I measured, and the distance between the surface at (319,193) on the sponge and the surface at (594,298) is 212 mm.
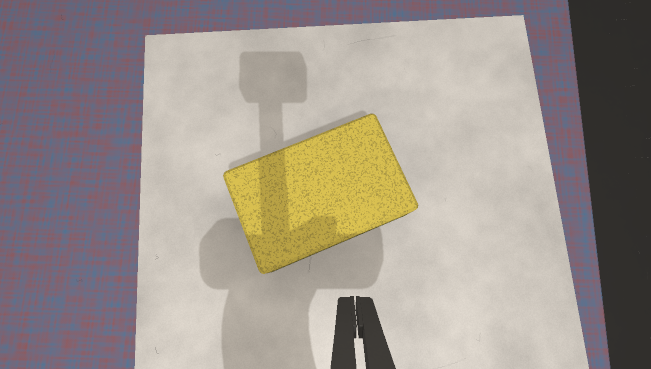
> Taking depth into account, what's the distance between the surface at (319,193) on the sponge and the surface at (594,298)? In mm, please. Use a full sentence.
A straight line from the surface at (319,193) on the sponge to the surface at (594,298) would be 212 mm long.
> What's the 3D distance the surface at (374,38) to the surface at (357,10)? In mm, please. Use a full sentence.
From the surface at (374,38) to the surface at (357,10) it is 30 mm.
